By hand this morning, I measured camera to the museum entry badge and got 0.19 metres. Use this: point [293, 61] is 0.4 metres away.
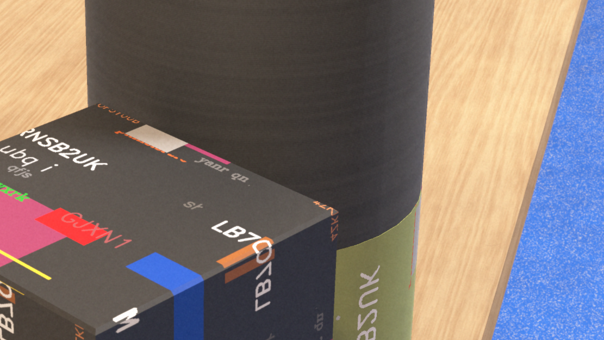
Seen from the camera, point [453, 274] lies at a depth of 0.73 metres.
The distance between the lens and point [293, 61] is 0.4 metres.
